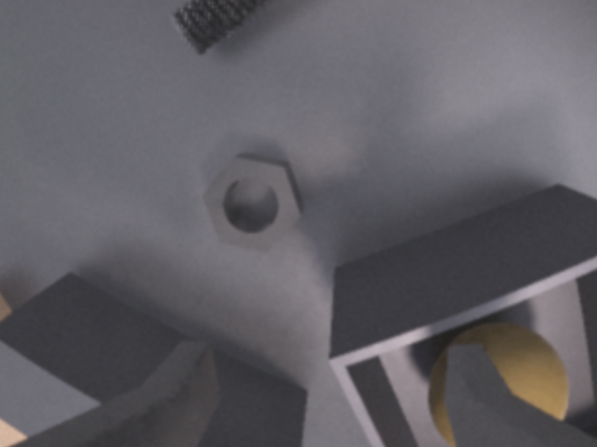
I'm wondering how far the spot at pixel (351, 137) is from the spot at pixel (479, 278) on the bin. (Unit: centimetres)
7.6 cm

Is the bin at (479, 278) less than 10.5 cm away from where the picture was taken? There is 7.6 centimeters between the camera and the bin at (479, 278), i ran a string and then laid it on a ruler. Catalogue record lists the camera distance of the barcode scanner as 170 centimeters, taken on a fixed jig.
yep

